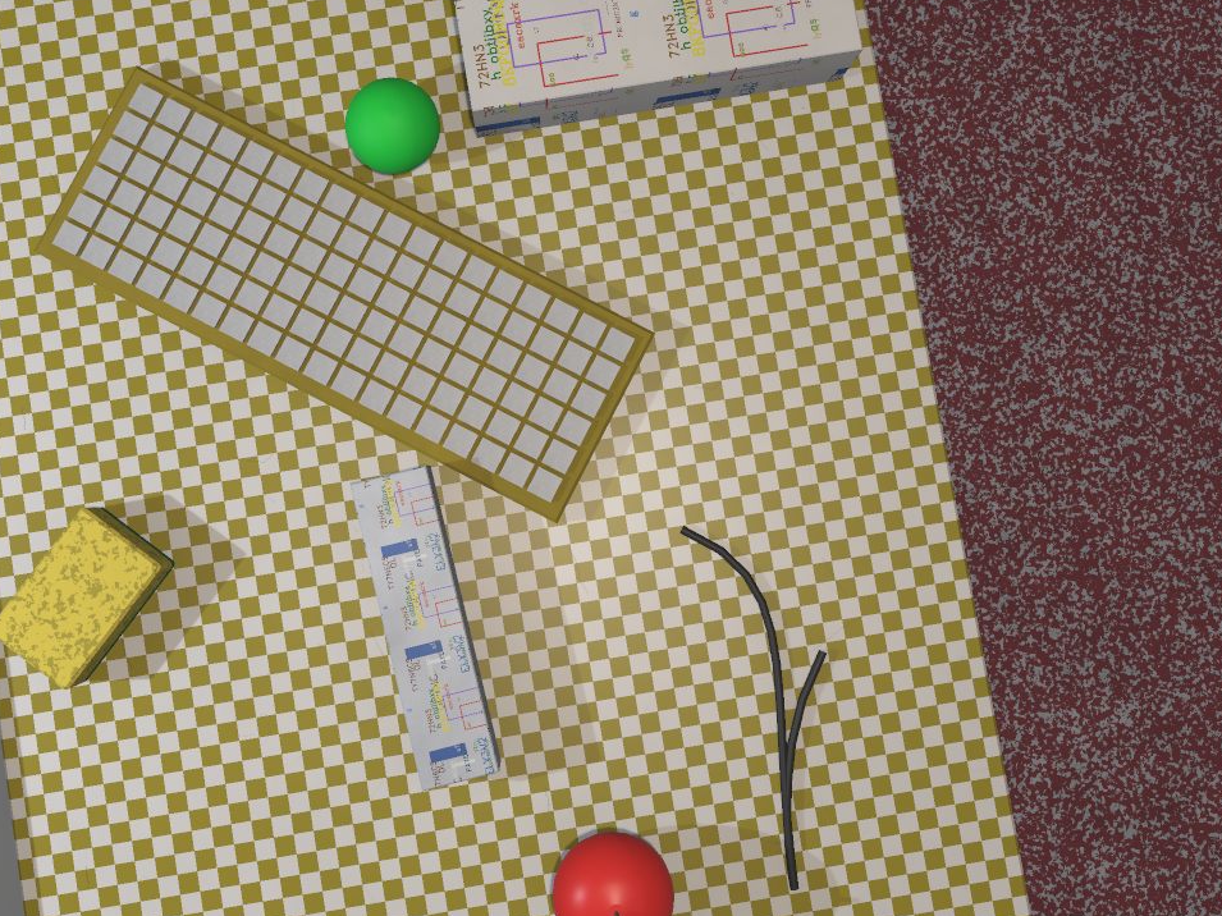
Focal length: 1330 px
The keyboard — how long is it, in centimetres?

35.6 cm.

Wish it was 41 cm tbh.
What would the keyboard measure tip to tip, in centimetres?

35.6 cm.

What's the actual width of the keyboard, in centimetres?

12.8 cm.

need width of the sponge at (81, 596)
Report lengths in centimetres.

6.3 cm.

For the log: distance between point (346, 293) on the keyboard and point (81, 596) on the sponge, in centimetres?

23.5 cm.

